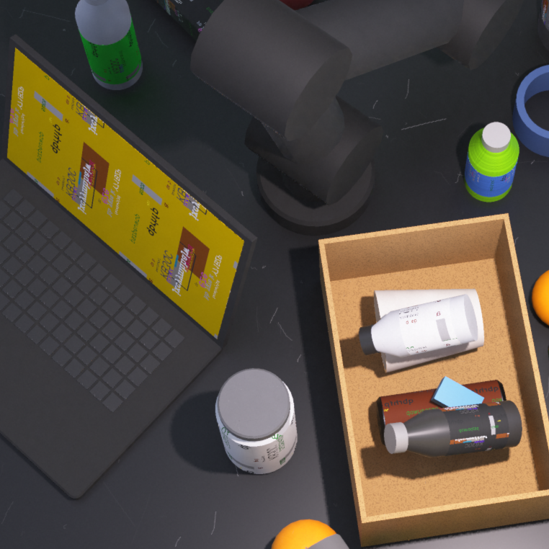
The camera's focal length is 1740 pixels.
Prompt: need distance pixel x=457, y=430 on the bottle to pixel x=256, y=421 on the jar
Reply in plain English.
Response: A string stretched from pixel x=457, y=430 on the bottle to pixel x=256, y=421 on the jar would measure 0.2 m.

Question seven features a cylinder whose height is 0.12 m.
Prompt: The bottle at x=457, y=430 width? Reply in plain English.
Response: In reality, the bottle at x=457, y=430 is 0.05 m wide.

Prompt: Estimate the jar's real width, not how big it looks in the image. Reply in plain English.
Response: For the jar, the width is 0.08 m.

